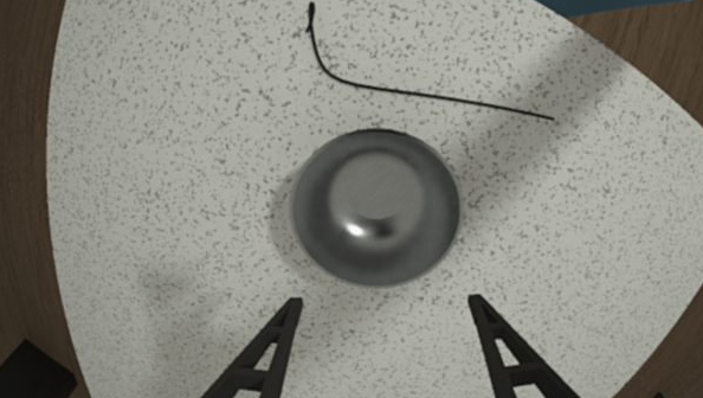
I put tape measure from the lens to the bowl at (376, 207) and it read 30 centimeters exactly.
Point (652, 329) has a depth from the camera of 35 centimeters.
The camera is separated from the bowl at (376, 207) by 30 centimeters.
